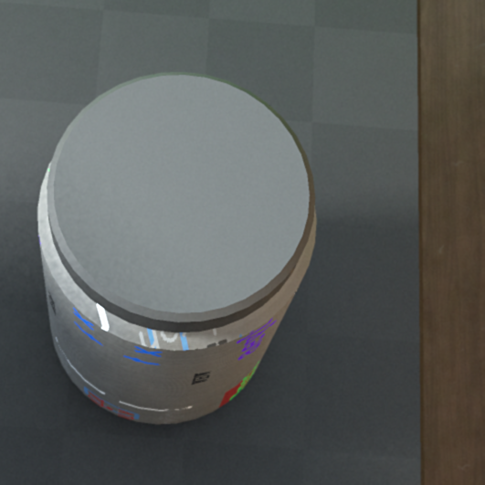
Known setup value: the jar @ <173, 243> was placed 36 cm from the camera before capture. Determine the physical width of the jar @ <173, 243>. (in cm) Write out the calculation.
Distance from the camera: about 36.0 cm (from the question)
Edge pixels: (43, 183), (288, 305)
Span in the image = sqrt((288 - 43)^2 + (305 - 183)^2) = 274 px
Focal length: about 1250 px
True span = distance from the camera * span in the image / focal length = 36.0 * 274 / 1250 = 7.9 cm
